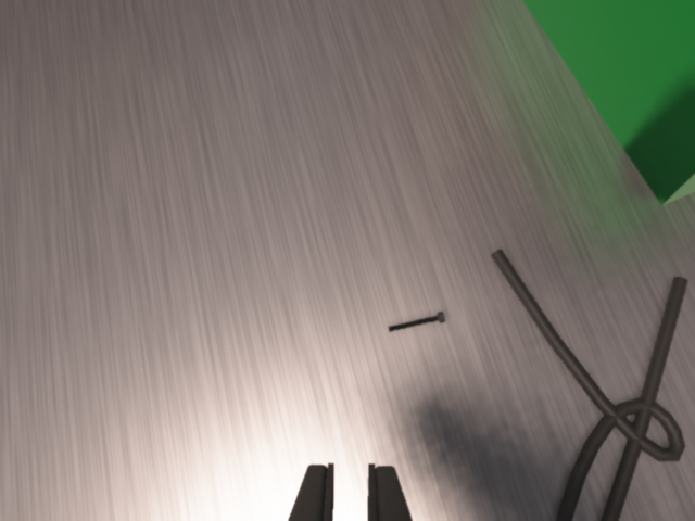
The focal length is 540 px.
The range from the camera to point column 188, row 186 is 25 cm.
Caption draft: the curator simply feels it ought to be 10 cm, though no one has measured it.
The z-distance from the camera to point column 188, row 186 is 25 cm.
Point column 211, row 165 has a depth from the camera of 26 cm.
